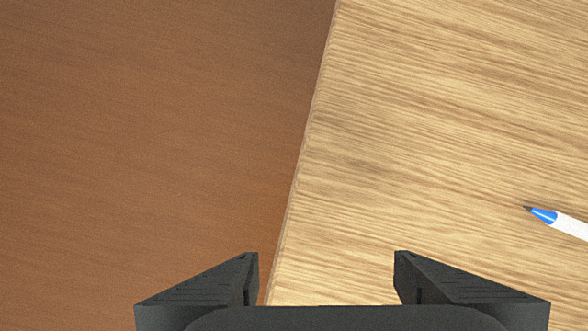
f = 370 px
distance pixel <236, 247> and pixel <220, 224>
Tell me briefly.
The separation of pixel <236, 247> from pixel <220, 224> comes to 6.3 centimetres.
Straight line: 6.3 centimetres.
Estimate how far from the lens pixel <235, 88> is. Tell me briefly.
Depth: 95.6 centimetres.
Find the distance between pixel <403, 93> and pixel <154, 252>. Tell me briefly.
It comes to 67.3 centimetres.
